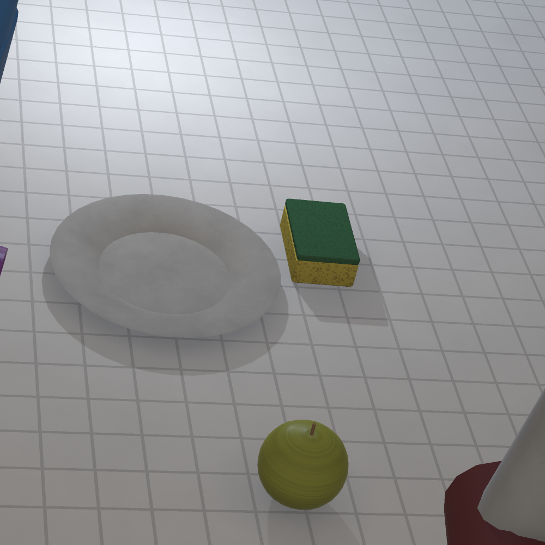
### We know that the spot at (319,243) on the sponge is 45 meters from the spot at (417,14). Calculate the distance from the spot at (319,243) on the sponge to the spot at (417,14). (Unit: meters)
About 0.54 meters, going by the photo. Is 45 meters a typo?

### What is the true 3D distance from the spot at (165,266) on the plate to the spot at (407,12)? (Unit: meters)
Somewhere around 0.61 meters.

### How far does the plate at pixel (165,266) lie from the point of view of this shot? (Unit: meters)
Looks like 1.37 meters.

